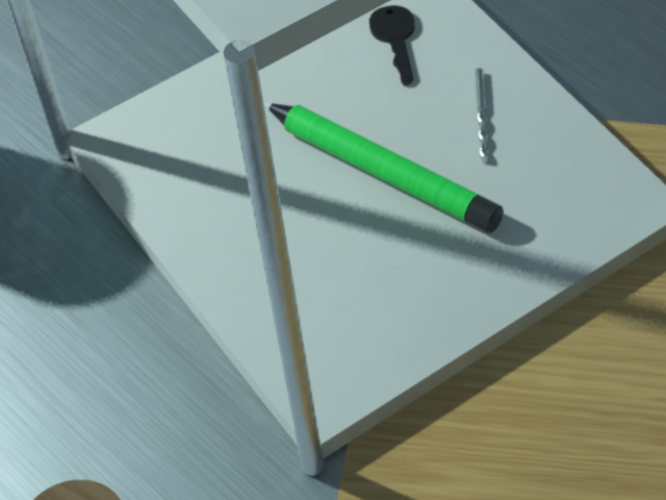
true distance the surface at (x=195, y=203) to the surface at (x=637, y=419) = 23.6 cm
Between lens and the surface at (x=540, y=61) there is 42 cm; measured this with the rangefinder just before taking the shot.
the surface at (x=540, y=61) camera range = 42 cm
